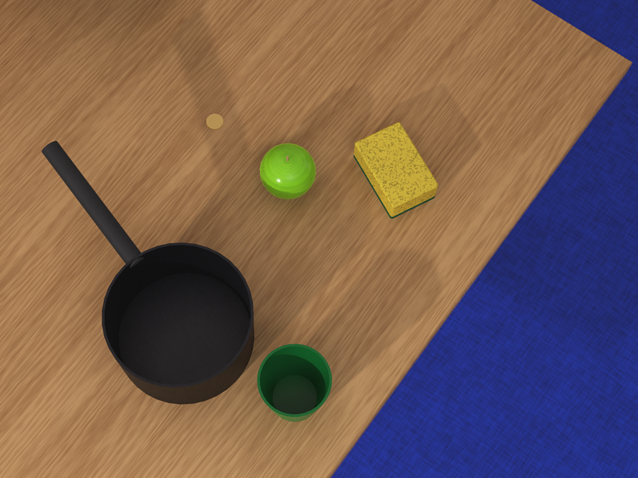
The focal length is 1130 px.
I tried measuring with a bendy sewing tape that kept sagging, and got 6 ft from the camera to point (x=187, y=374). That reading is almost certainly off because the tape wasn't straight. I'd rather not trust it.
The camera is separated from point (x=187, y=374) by 4.4 ft.
